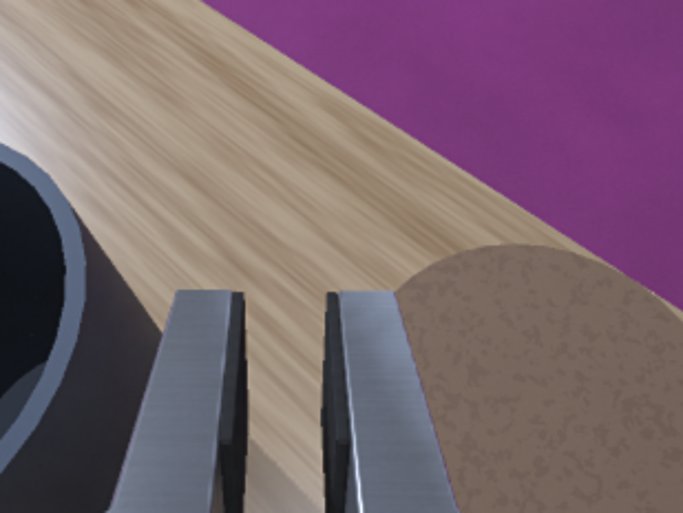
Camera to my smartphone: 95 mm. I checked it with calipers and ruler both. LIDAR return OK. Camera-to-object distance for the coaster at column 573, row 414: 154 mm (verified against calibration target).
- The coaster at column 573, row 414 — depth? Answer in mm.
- 154 mm.
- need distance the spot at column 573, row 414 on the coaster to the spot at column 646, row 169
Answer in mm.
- 71 mm.
